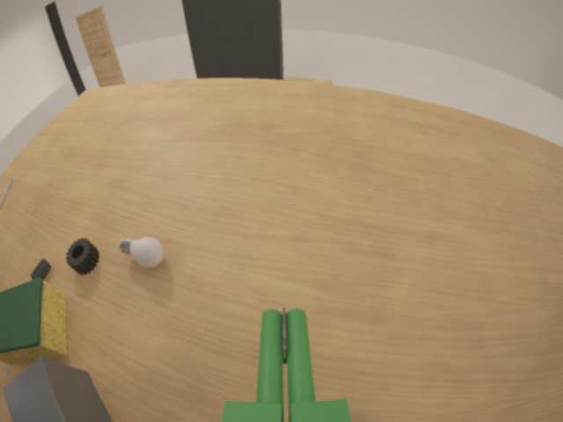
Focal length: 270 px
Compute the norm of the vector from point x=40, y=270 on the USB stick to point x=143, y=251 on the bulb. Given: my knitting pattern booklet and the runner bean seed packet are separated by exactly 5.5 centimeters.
about 14.5 centimeters
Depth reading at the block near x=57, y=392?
about 10.3 centimeters
